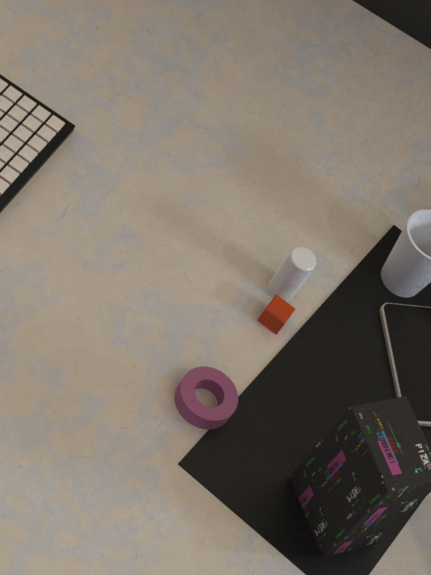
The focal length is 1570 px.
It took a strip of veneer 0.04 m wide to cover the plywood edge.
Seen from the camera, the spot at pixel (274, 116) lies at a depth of 1.86 m.
